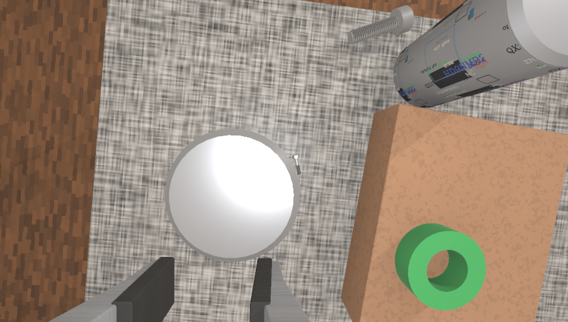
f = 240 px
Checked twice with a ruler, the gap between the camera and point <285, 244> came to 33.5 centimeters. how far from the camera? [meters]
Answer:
0.335 meters.
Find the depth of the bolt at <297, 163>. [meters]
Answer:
0.324 meters.
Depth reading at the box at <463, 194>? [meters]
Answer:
0.272 meters.
